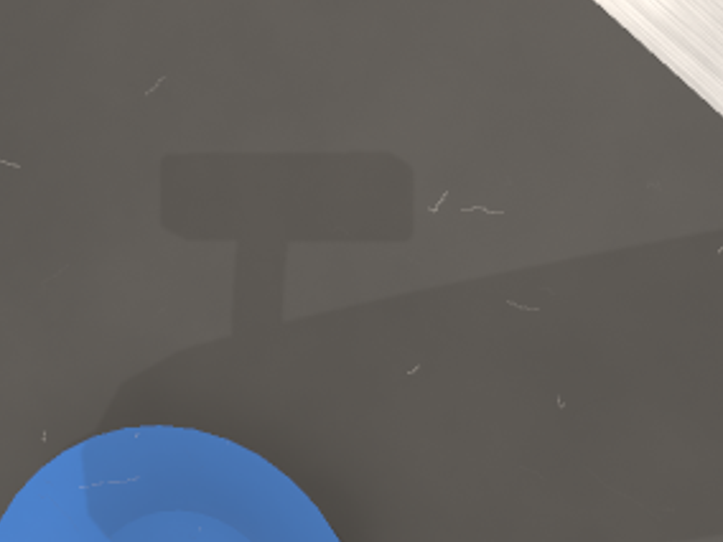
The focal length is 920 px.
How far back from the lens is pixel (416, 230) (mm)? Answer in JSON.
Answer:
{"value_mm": 324}
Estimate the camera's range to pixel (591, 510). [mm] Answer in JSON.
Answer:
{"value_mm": 301}
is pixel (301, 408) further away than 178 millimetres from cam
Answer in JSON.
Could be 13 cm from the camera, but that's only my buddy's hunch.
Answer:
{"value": true}
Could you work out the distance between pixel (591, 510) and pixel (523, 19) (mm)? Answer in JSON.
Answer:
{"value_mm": 169}
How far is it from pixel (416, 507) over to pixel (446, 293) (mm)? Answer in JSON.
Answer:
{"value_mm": 76}
